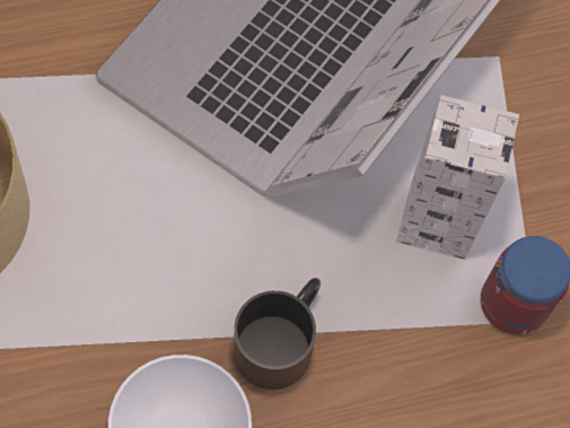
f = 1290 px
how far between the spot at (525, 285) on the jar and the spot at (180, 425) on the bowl 35.5 cm
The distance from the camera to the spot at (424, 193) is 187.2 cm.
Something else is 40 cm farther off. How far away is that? 227.2 cm
